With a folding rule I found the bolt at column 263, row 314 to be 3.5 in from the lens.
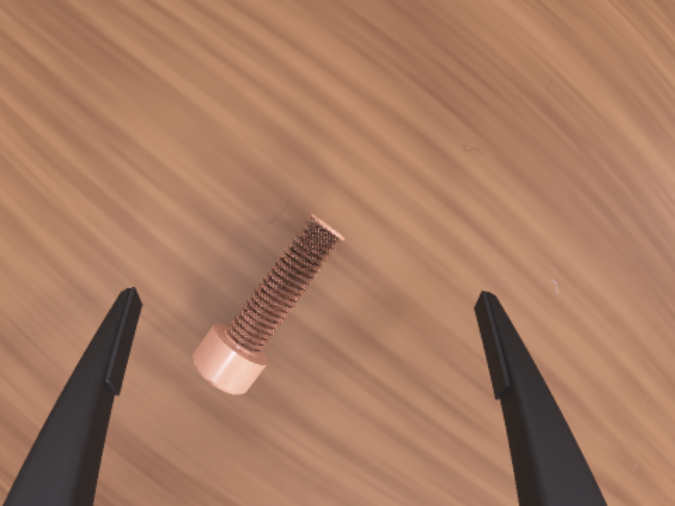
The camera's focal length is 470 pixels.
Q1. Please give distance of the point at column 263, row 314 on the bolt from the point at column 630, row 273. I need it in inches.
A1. 3.6

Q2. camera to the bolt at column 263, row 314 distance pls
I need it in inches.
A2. 3.5

